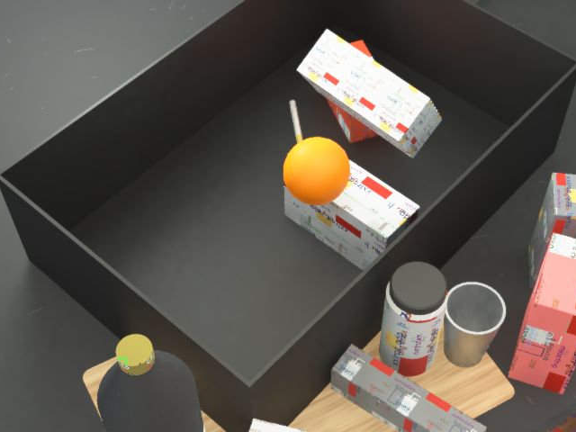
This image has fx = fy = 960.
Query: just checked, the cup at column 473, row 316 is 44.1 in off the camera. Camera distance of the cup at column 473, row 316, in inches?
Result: 44.1 in
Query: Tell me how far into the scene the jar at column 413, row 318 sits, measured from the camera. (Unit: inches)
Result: ~39.8 in
